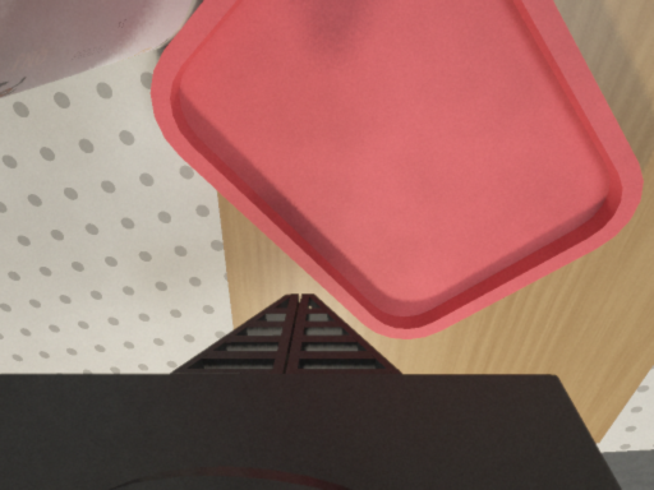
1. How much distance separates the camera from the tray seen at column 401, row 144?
about 15.7 centimeters
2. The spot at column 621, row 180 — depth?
about 15 centimeters
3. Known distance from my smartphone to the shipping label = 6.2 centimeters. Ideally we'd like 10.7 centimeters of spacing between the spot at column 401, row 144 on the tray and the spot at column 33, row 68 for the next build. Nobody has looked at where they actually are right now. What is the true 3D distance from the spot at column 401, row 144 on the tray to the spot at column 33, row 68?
about 11.7 centimeters
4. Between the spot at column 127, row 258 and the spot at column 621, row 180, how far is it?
about 21.6 centimeters
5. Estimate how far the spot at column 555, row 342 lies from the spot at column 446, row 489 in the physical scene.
about 18.1 centimeters
